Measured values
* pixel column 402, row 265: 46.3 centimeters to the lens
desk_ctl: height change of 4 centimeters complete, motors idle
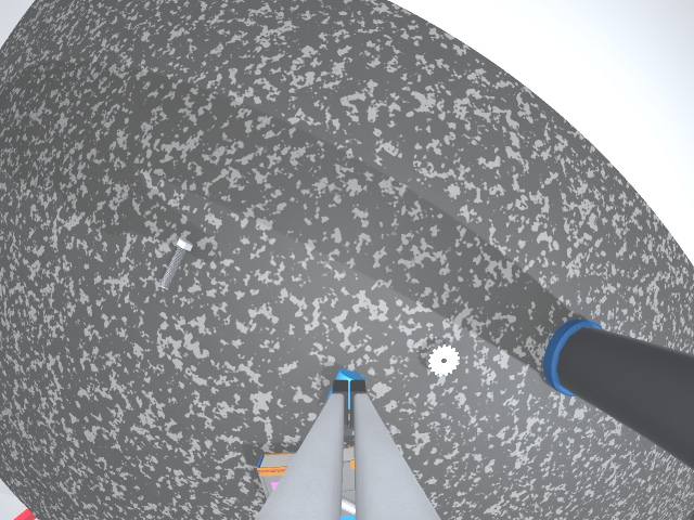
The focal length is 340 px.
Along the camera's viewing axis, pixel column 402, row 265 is 46.3 centimeters out.
